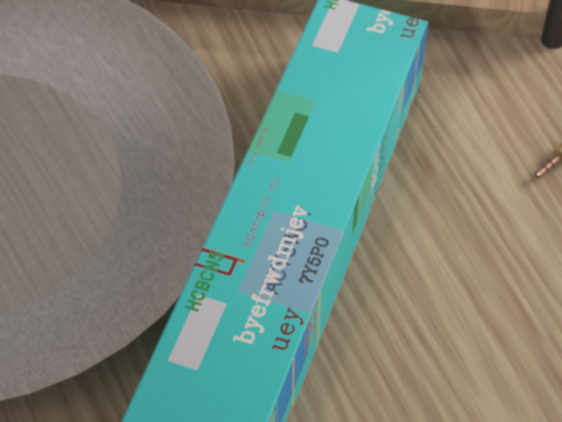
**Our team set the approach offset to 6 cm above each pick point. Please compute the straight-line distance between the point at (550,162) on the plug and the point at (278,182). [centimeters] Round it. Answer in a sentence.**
Taking depth into account, the point at (550,162) on the plug and the point at (278,182) are 12 cm apart.

